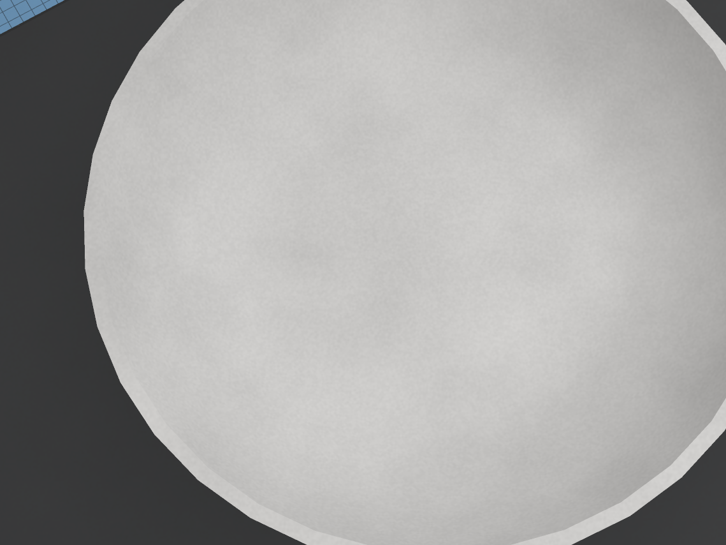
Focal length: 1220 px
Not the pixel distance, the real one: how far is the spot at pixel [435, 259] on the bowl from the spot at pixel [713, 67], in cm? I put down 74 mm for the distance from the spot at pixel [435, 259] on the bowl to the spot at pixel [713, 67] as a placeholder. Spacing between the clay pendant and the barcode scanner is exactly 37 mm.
7.2
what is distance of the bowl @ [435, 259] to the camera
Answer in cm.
27.1
